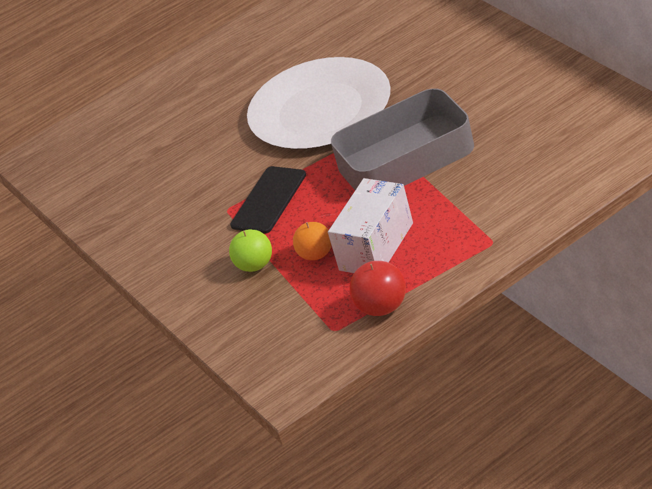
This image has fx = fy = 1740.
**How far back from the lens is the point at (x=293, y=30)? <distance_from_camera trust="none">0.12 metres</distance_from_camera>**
Approximately 3.17 metres

